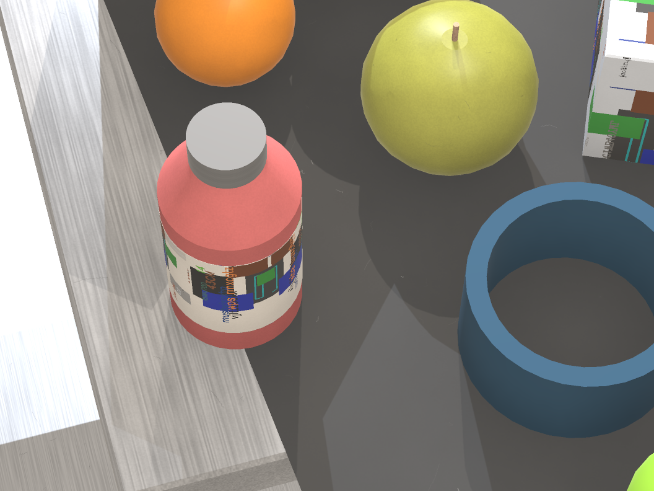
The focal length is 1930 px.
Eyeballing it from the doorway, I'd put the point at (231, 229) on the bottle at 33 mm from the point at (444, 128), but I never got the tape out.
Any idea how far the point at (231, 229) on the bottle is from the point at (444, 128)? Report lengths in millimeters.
Somewhere around 117 mm.

